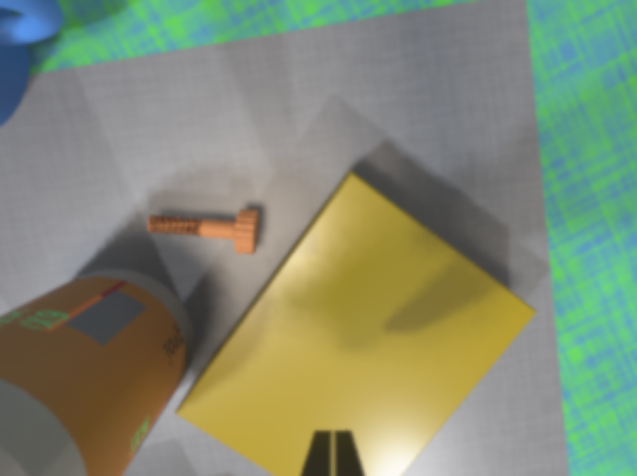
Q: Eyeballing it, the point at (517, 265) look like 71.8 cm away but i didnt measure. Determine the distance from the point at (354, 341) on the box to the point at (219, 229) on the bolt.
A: 7.4 cm
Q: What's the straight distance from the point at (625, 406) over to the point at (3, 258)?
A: 30.3 cm
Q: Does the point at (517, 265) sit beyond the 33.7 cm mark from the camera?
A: no
